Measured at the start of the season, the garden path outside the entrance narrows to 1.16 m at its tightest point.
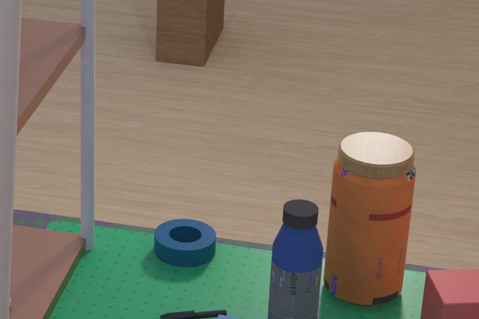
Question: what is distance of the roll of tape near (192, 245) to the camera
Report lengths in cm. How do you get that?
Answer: True size ≈ 5.9 cm
Edges: (154, 243), (215, 243)
Apparent size = 215 - 154 = 61 px
Focal length ≈ 1410 px
Depth = focal length · true size / apparent size = 1410 · 5.9 / 61 = 136.4 cm
